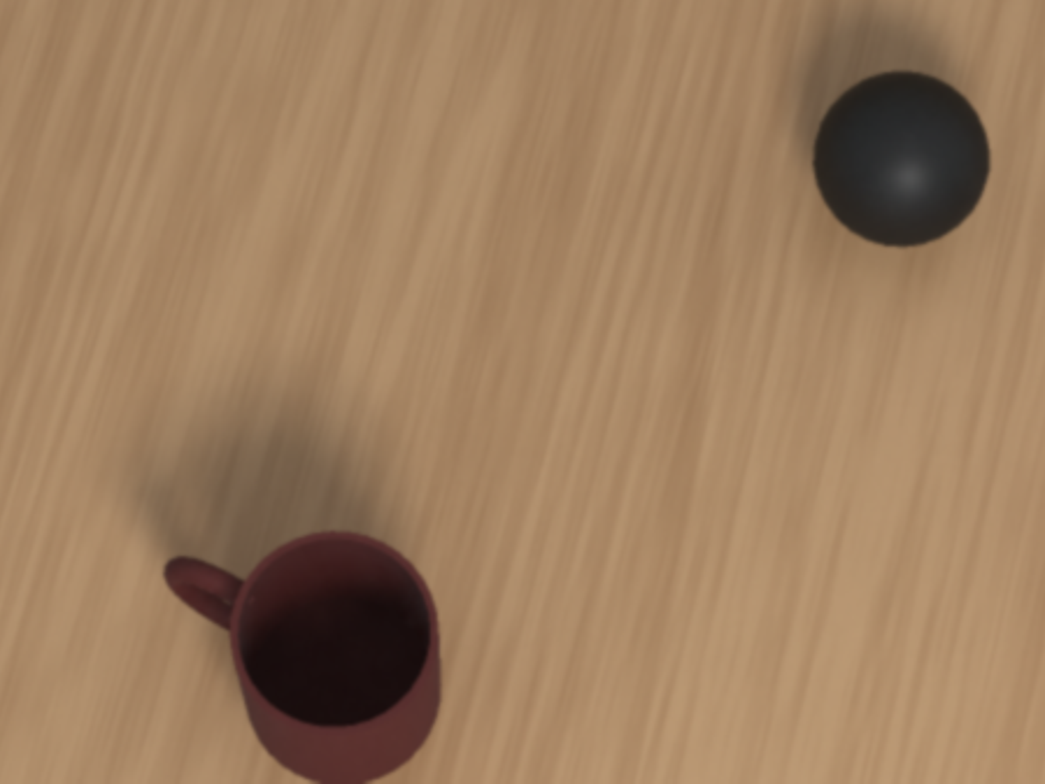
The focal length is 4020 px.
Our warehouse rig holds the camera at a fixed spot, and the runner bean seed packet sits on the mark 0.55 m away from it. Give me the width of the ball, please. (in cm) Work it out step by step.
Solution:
Distance from the camera ≈ 159.4 cm
Endpoints: (840, 221), (961, 99)
Span in pixels = √((961 - 840)² + (221 - 99)²) = 172 px
Actual span = distance from the camera × span in pixels / focal length = 159.4 × 172 / 4020 = 6.8 cm
